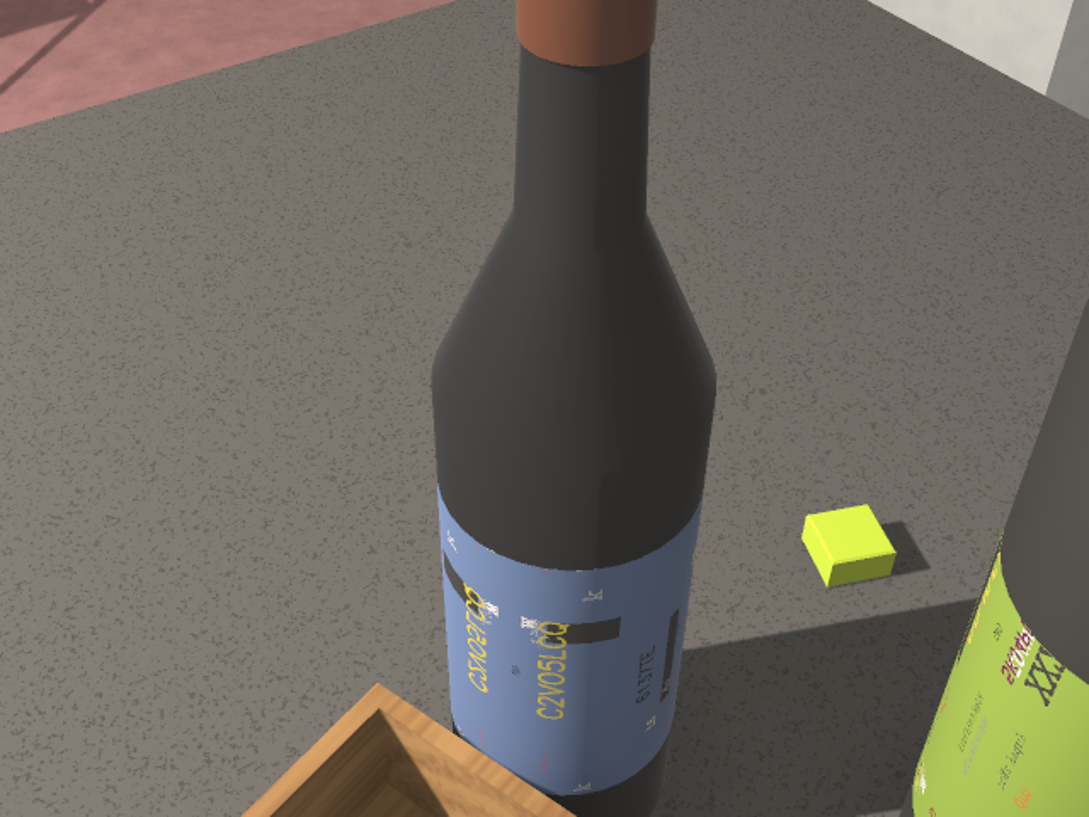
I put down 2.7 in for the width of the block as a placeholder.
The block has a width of 1.2 in.
